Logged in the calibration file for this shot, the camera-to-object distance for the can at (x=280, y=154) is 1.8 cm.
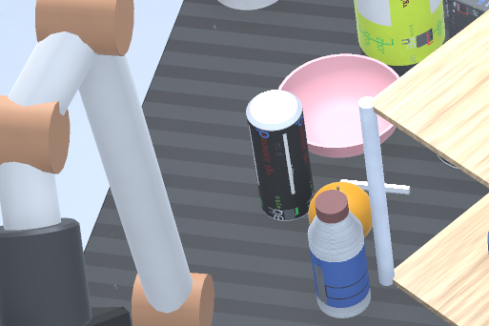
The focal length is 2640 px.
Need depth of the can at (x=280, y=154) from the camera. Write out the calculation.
1.8 cm can't be right, so I'll go by the picture.
Actual span ≈ 5.2 cm
Edges: (253, 159), (308, 151)
Span in pixels = √((308 − 253)² + (159 − 151)²) = 56 px
Distance from the camera = focal length × actual span / span in pixels = 2640 × 5.2 / 56 = 245.1 cm
